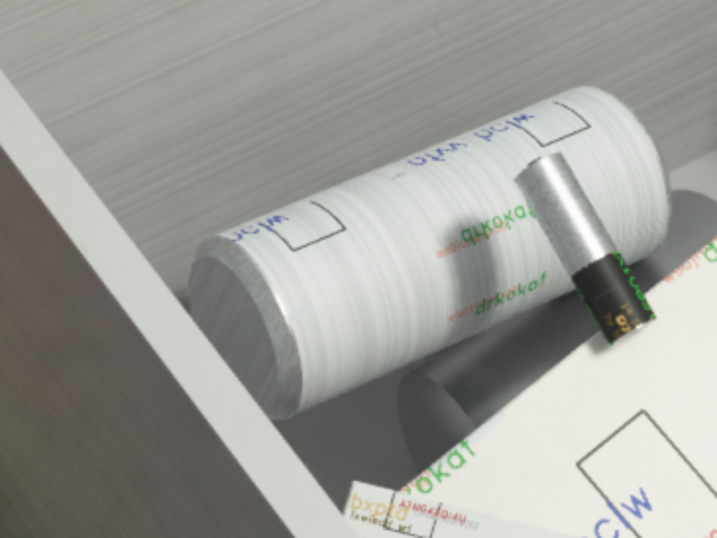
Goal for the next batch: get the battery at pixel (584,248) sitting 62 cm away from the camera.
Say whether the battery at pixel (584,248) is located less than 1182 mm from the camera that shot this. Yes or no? Yes
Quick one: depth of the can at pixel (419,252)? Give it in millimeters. 783 mm
